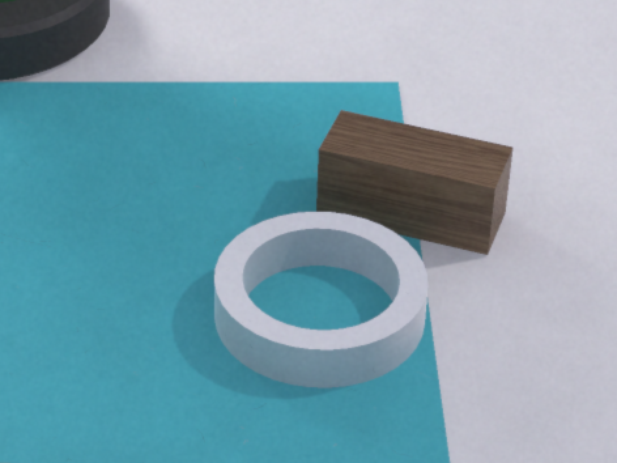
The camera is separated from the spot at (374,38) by 111.9 cm.
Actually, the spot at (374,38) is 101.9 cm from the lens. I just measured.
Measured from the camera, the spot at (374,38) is 101.9 cm away.
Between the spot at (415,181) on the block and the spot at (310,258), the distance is 6 cm.
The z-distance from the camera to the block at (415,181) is 86.3 cm.
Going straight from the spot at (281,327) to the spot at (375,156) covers 11.1 cm.
